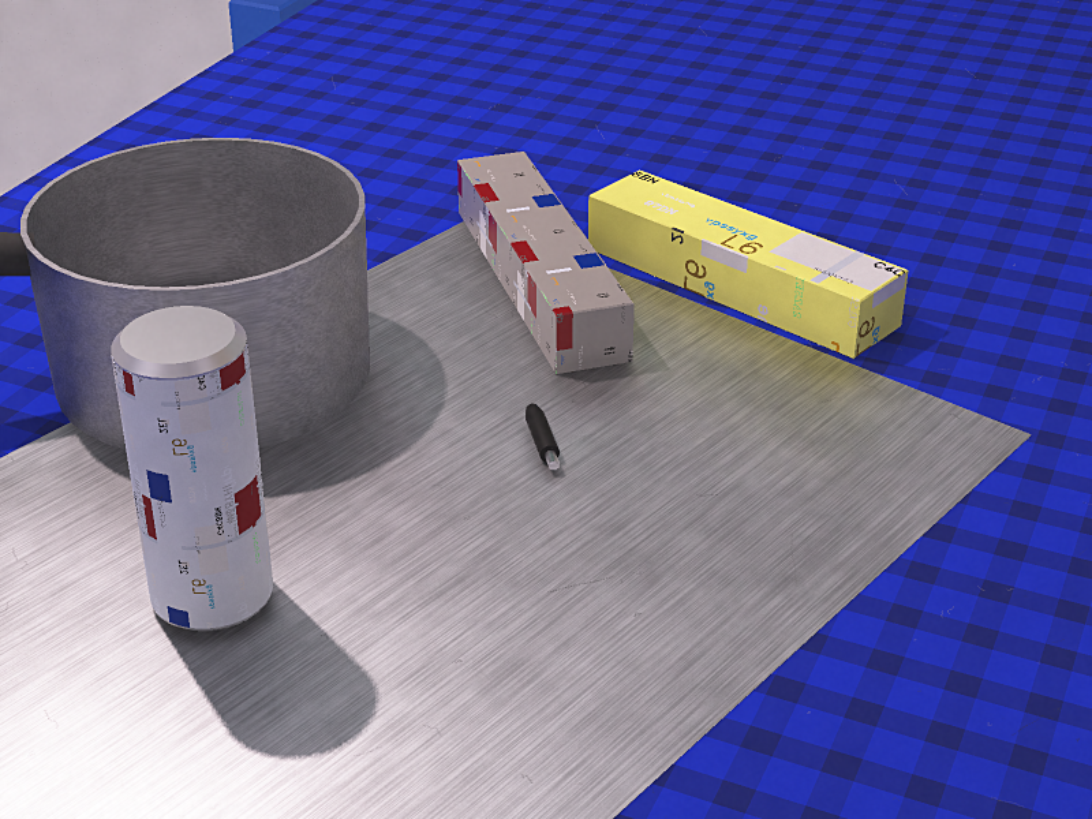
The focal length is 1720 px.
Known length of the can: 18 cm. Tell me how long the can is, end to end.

I'll go with the given 18 cm.

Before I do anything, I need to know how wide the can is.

7 cm

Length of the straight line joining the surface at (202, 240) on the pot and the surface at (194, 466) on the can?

Straight line: 40 cm.

